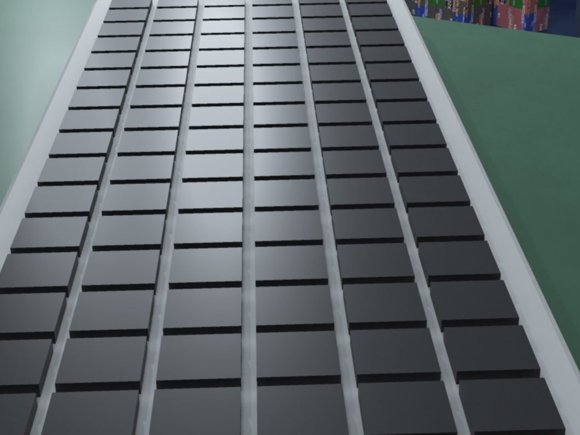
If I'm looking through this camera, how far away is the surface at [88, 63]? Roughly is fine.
Approx. 0.39m.
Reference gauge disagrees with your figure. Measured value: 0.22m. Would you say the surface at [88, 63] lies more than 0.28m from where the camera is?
Nope.
